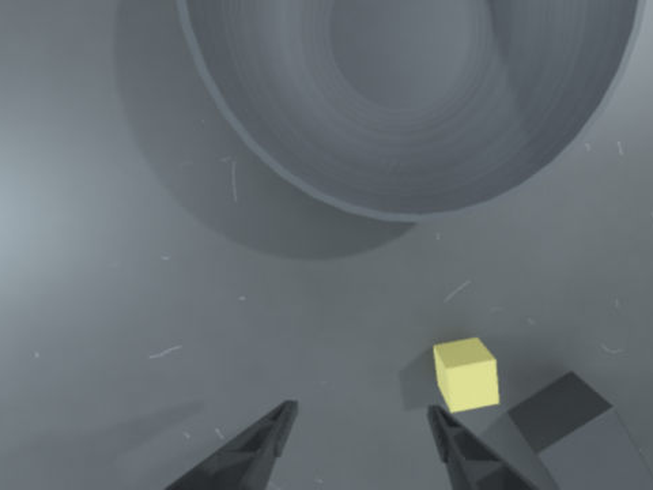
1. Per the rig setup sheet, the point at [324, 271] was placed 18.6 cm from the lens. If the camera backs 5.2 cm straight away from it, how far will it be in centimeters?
That would be 23.8 cm.
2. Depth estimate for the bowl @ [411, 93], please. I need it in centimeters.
The camera is separated from the bowl @ [411, 93] by 16.1 cm.
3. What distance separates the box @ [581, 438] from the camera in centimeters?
The depth of the box @ [581, 438] is 16.5 cm.
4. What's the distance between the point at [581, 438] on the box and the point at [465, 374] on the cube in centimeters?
The 3D distance between the point at [581, 438] on the box and the point at [465, 374] on the cube comes to 7.2 cm.
